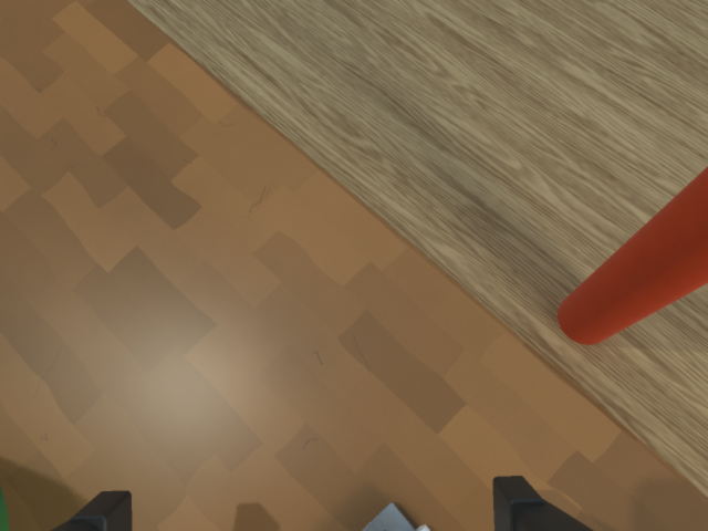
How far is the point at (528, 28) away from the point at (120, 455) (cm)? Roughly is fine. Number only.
116

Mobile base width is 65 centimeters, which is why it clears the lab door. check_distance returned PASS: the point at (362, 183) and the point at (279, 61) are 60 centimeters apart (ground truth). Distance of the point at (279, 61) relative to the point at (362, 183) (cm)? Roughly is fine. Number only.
60

